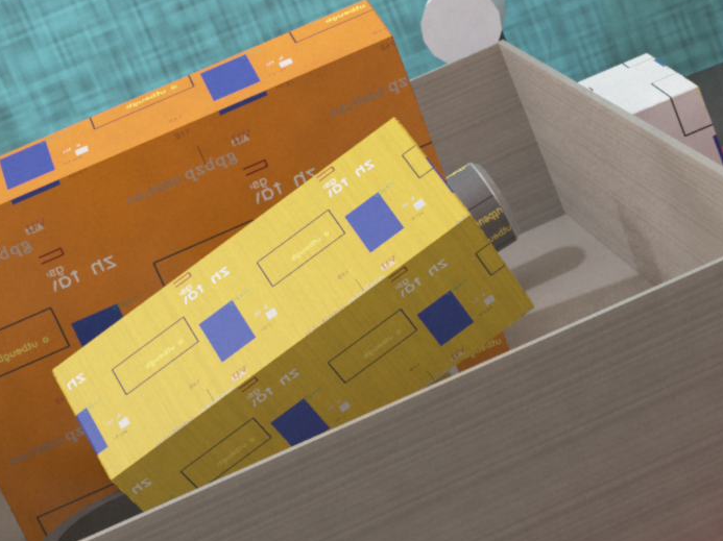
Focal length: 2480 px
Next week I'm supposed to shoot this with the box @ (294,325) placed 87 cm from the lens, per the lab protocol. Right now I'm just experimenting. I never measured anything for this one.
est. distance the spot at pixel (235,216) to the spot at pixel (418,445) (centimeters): 35
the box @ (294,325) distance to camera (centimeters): 103
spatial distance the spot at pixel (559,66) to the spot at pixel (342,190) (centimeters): 75
